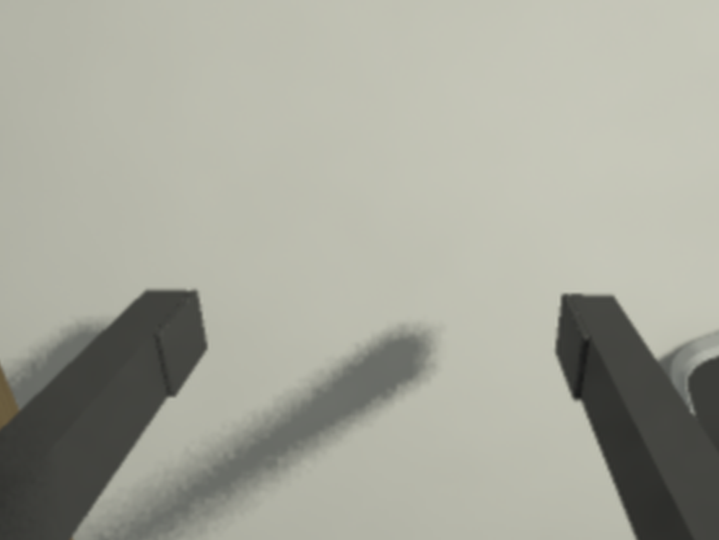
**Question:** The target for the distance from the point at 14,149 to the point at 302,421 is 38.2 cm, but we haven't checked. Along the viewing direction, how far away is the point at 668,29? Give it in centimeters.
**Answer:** 11 cm

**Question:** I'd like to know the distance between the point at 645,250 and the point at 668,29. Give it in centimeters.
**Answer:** 5.9 cm

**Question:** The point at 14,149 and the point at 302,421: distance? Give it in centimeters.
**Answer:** 11.2 cm

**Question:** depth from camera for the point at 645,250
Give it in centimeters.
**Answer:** 13.8 cm

